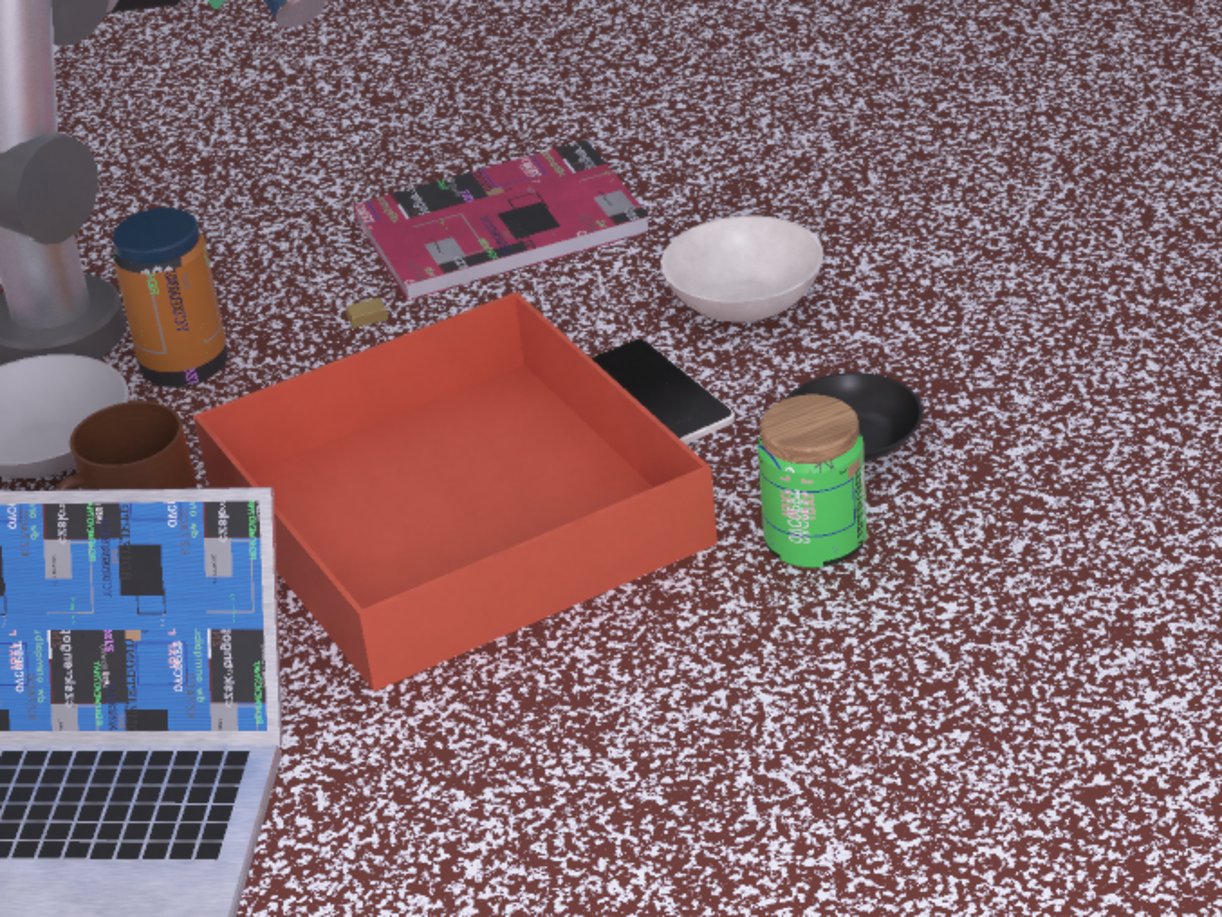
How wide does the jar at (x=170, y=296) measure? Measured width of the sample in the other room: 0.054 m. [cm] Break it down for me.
Depth ≈ 233.7 cm
Opposite edges: (125, 307), (213, 288)
Size in the image = sqrt((213 - 125)^2 + (307 - 288)^2) = 90 px
Focal length ≈ 2720 px
Real size = depth * size in the image / focal length = 233.7 * 90 / 2720 = 7.7 cm
